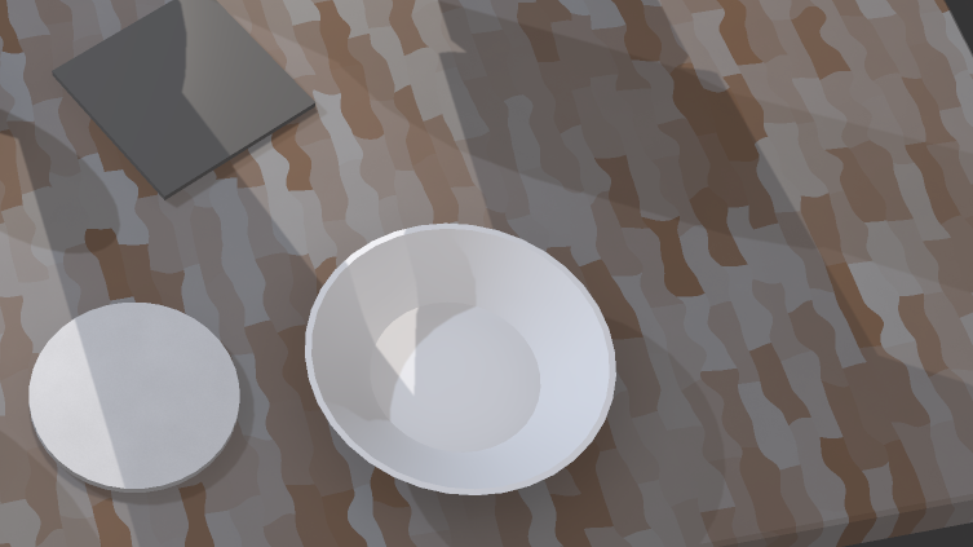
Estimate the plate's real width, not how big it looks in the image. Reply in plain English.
The width across the plate works out to 14 centimeters.
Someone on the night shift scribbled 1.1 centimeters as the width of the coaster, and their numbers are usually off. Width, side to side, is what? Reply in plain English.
Width-wise, the coaster comes in at 9.6 centimeters.
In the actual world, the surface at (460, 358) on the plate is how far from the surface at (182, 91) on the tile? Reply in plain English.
In the real scene, the surface at (460, 358) on the plate and the surface at (182, 91) on the tile are separated by 19.9 centimeters, point to point.
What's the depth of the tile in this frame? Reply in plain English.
The tile is at a depth of 117.1 centimeters.
